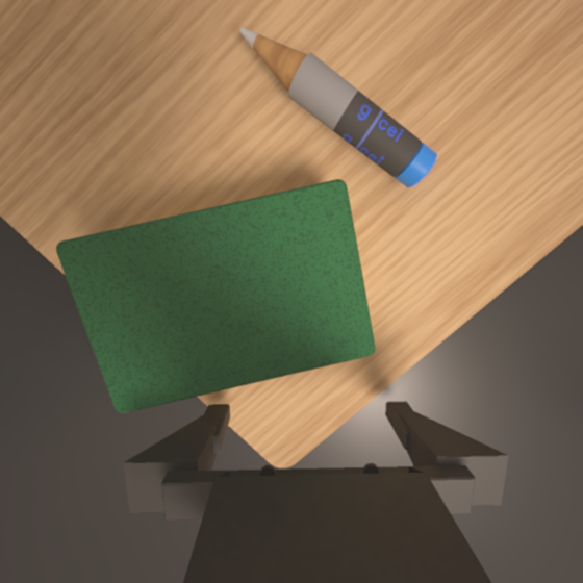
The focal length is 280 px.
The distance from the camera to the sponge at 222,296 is 0.112 m.
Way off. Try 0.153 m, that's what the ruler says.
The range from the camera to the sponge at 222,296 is 0.153 m.
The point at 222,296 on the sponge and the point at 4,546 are 0.276 m apart.
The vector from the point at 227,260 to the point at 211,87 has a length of 0.11 m.
